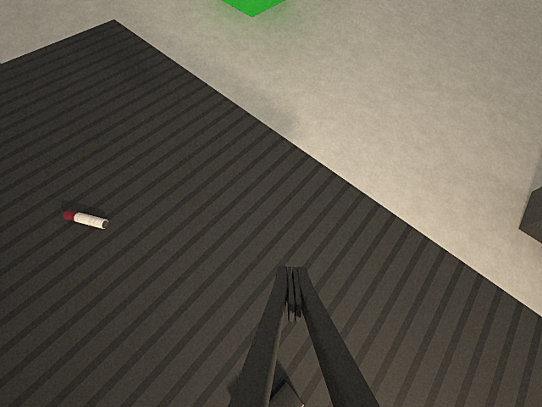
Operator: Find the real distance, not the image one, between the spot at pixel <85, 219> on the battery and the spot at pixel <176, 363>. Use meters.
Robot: 0.175 m
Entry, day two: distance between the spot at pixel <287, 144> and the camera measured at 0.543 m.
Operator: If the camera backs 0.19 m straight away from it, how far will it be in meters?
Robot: 0.733 m
